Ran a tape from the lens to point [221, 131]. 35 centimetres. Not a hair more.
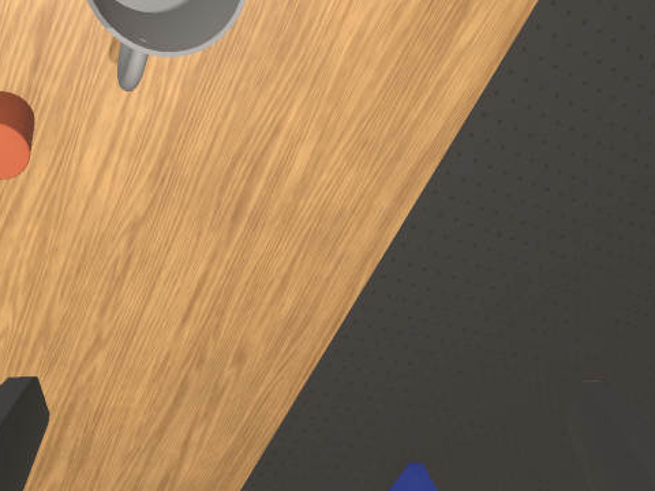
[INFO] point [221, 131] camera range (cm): 35
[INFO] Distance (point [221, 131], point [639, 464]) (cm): 32
